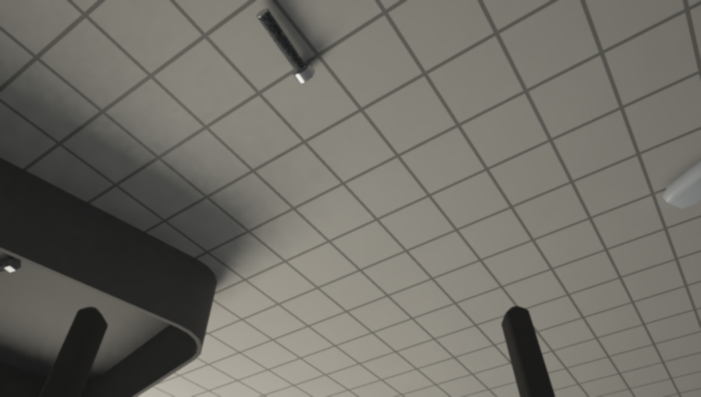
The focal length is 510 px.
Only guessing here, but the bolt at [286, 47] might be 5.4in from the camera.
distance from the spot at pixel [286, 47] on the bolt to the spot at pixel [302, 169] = 2.9in.
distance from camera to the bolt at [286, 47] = 8.5in.
